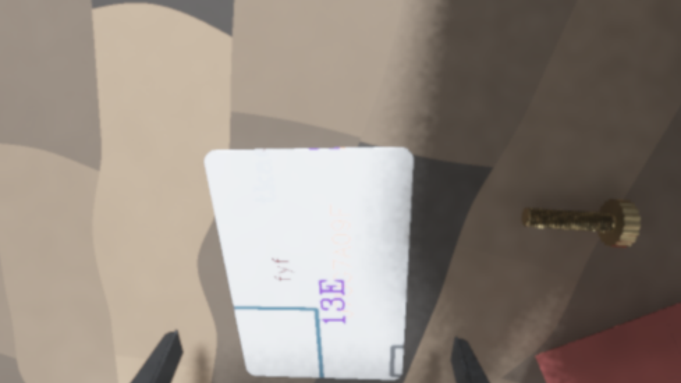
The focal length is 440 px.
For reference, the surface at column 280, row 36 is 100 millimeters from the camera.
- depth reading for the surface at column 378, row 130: 110 millimeters
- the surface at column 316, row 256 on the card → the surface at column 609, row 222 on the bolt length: 75 millimeters
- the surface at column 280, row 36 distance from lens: 100 millimeters
